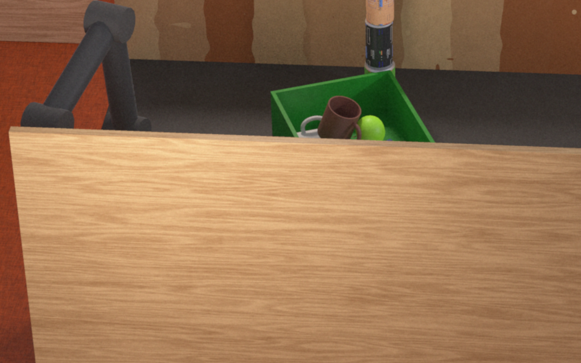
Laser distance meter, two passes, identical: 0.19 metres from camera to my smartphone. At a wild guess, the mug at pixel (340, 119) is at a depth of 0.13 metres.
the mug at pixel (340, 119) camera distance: 5.4 metres.
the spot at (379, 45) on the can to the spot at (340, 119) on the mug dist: 0.3 metres.
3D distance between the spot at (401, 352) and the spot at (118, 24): 0.93 metres.
